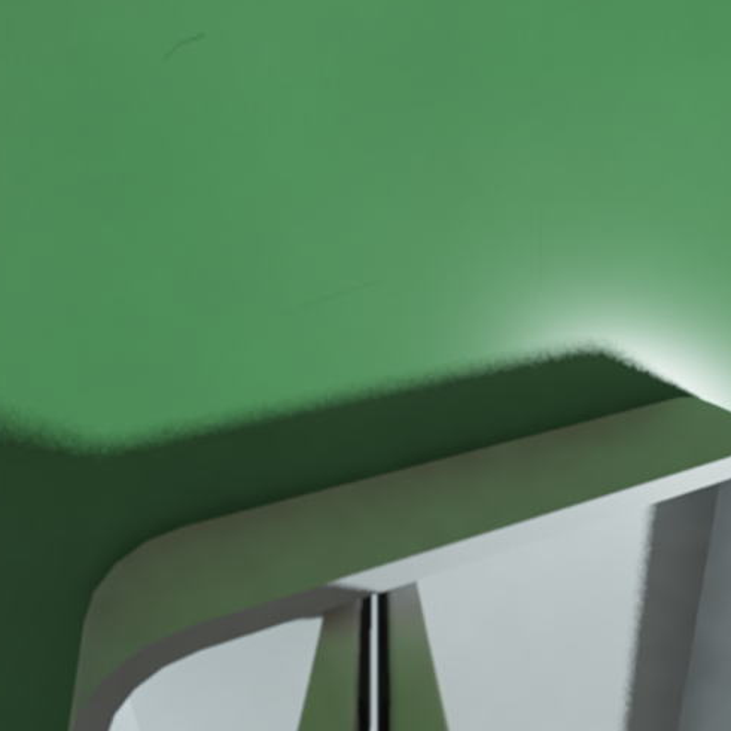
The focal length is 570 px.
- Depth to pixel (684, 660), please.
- 173mm
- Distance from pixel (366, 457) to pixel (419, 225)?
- 47mm
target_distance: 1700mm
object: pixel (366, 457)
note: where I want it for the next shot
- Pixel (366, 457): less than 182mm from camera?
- Yes
